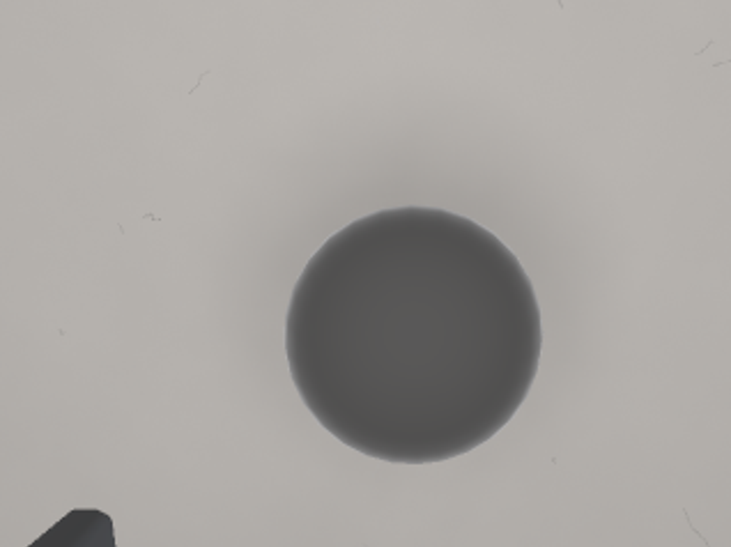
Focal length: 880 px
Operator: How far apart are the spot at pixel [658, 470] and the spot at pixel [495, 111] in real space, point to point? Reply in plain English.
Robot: Roughly 12.4cm in a straight line.
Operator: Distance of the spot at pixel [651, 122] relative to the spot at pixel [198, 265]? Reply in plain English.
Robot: The distance is about 13.7cm.
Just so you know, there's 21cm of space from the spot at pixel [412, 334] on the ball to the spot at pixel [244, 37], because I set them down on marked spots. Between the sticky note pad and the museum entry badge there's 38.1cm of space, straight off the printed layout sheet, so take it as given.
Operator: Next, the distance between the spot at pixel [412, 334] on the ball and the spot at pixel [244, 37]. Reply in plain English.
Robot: The stated value is 21cm.
